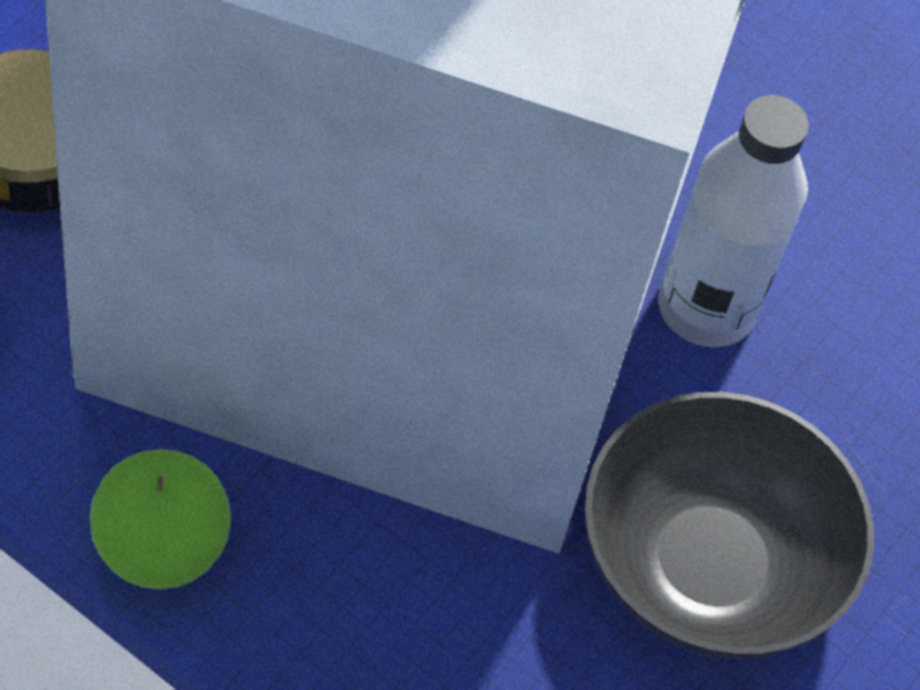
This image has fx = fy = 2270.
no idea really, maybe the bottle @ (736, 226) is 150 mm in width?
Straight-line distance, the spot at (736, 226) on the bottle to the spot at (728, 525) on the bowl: 148 mm.
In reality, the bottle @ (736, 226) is 50 mm wide.
